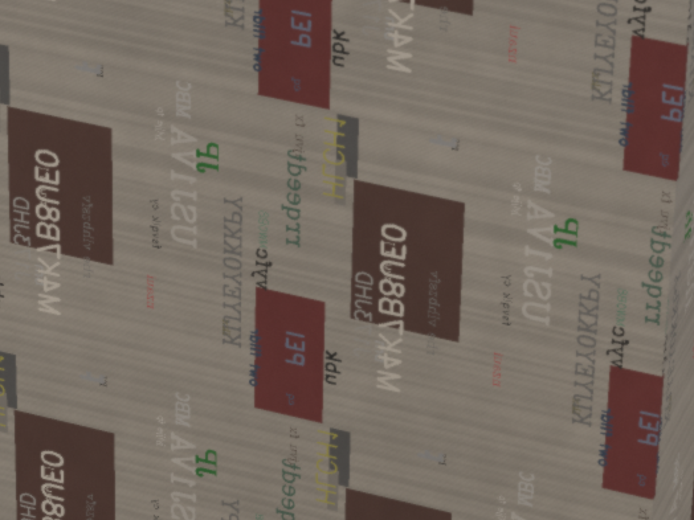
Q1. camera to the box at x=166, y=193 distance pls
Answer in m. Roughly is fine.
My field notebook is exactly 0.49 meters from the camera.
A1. 0.74

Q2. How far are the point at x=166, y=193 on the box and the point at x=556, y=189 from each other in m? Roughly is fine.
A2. 0.07

